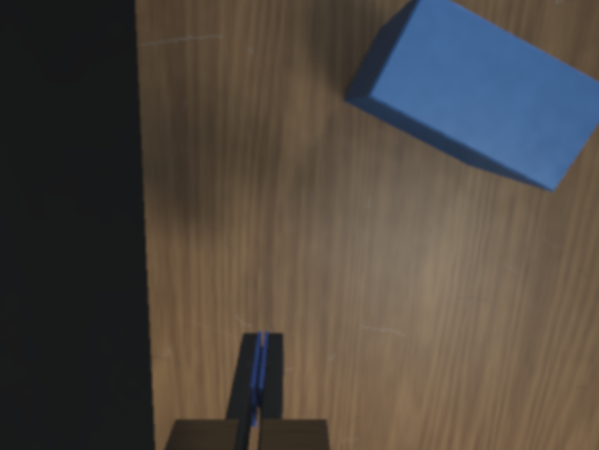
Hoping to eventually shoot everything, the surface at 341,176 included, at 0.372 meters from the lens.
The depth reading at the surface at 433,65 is 0.142 meters.
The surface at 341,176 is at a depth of 0.226 meters.
